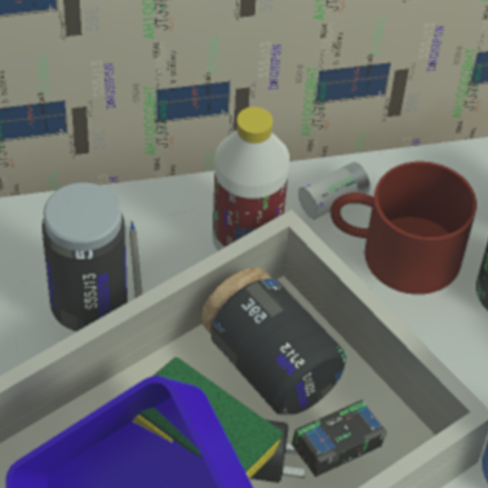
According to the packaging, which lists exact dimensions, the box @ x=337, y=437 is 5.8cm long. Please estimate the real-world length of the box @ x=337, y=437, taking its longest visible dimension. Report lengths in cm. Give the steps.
Real span ≈ 5.8 cm, as given
No estimate is needed, so the answer is 5.8 cm.
